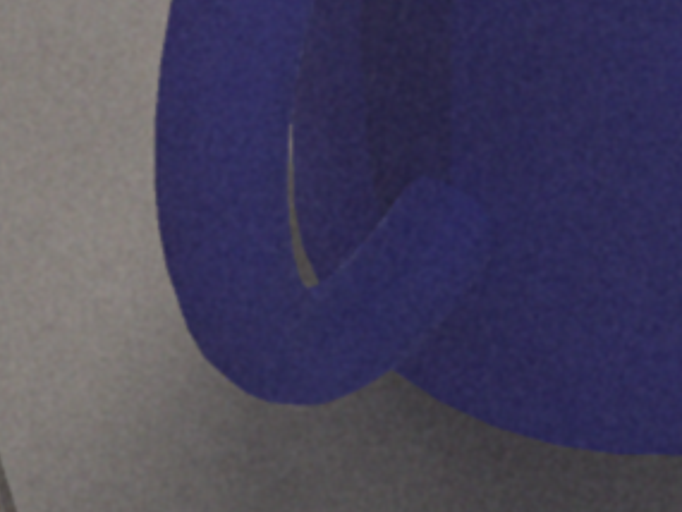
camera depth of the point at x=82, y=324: 0.273 m
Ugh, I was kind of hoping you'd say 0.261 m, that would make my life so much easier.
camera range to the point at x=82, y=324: 0.273 m
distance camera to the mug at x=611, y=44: 0.221 m
